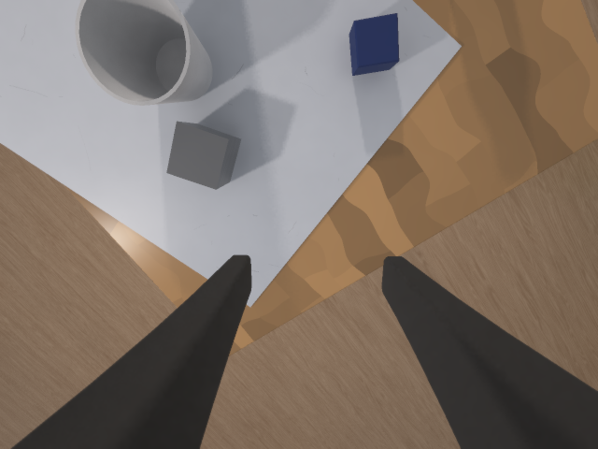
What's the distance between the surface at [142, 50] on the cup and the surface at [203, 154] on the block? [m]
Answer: 0.116 m
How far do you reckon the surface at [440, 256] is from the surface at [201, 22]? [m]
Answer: 1.184 m
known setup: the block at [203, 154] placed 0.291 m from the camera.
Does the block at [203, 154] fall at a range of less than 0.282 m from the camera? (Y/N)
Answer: N
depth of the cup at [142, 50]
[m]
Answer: 0.291 m
